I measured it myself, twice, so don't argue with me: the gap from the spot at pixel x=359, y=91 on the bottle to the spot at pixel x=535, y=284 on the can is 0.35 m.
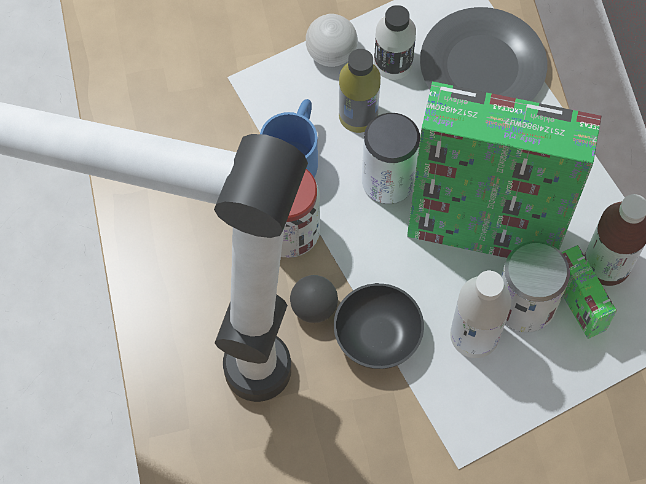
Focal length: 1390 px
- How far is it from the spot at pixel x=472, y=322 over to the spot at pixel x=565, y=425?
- The 3D distance between the spot at pixel x=472, y=322 and the spot at pixel x=565, y=425 comes to 0.2 m.
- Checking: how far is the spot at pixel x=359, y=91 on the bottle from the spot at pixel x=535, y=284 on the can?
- The distance from the spot at pixel x=359, y=91 on the bottle to the spot at pixel x=535, y=284 on the can is 0.35 m.
